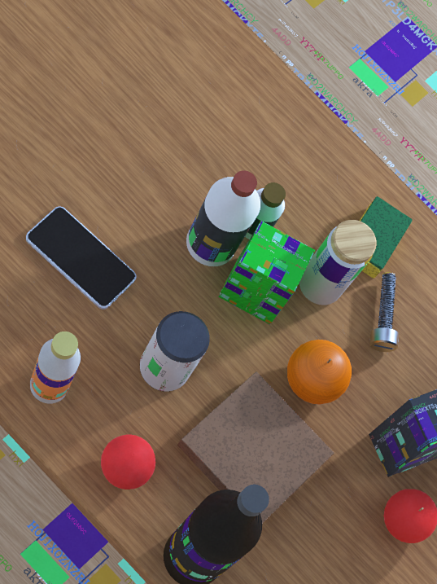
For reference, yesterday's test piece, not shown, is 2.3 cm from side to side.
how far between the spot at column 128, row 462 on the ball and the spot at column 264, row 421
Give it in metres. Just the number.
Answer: 0.2
